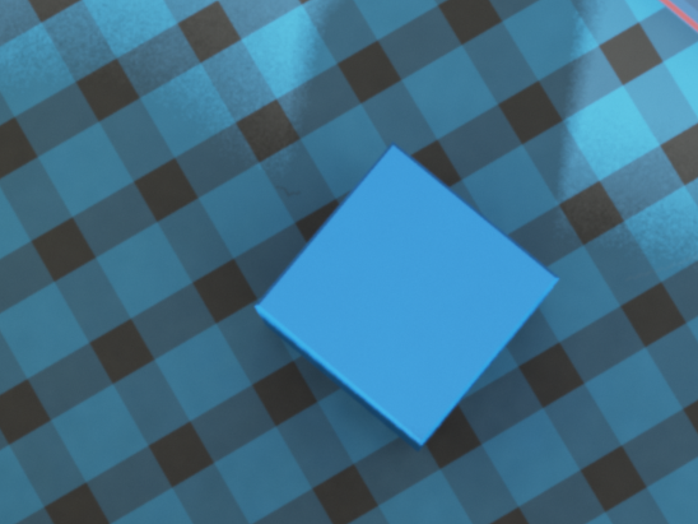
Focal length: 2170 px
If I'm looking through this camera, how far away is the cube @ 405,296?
399 millimetres

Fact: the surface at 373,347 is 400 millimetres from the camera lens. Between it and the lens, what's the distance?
400 millimetres

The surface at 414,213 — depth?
403 millimetres

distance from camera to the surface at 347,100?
446 millimetres

